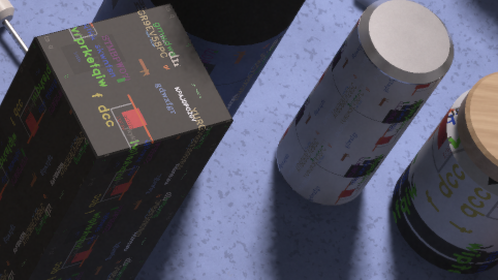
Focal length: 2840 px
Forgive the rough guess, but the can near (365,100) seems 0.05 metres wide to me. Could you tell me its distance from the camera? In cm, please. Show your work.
Real size ~ 5.2 cm
Edge pixels: (323, 74), (405, 129)
Apparent size = sqrt((405 - 323)**2 + (129 - 74)**2) = 99 px
Depth = focal length * real size / apparent size = 2840 * 5.2 / 99 = 149.2 cm
